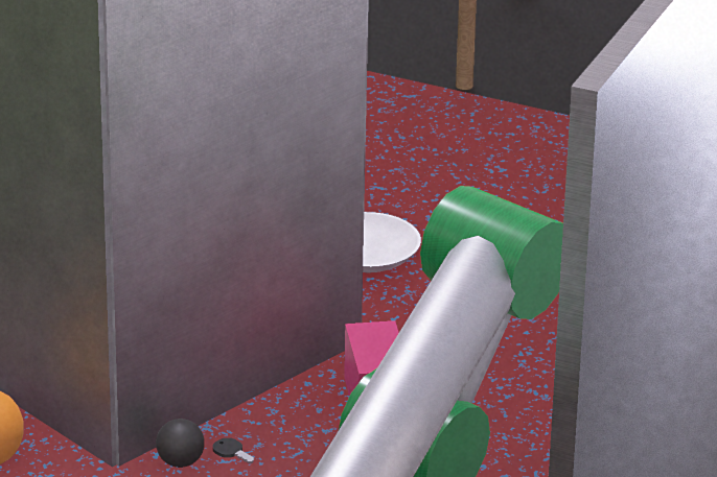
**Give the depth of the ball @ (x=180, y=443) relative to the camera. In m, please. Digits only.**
2.69

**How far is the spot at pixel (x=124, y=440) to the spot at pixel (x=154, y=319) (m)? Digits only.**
0.12

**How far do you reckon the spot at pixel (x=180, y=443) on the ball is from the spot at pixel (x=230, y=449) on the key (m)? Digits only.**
0.06

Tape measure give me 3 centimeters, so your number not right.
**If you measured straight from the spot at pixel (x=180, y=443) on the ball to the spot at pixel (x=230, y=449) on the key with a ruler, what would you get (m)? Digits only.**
0.03

